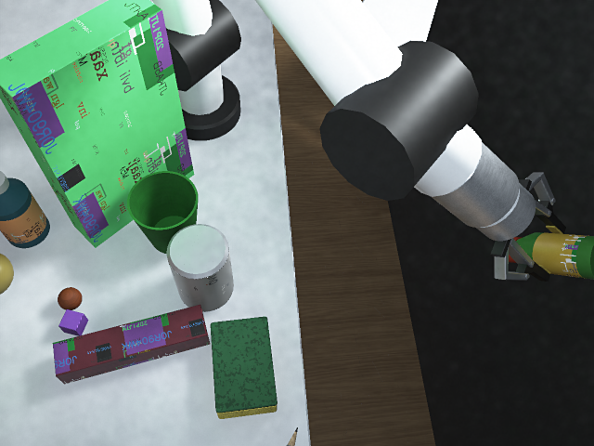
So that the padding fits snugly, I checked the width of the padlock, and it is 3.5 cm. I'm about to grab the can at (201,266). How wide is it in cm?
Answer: 6.9 cm
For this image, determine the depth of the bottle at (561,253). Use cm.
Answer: 59.9 cm
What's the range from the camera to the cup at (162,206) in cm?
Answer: 81 cm
